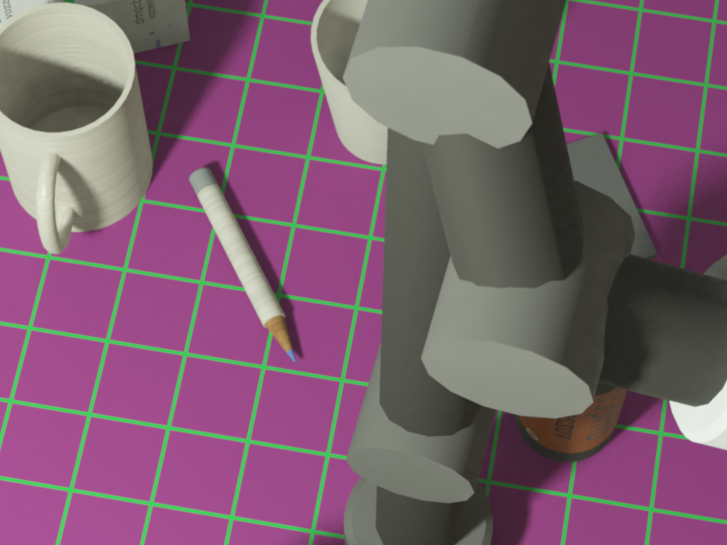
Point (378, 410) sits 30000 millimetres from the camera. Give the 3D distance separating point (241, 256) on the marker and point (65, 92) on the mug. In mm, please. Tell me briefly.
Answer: That's roughly 144 millimetres.
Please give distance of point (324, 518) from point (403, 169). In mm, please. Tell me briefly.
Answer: Close to 465 millimetres.
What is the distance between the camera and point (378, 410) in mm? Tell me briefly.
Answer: That 30000 millimetres doesn't fit this picture. I'd estimate 973 millimetres.
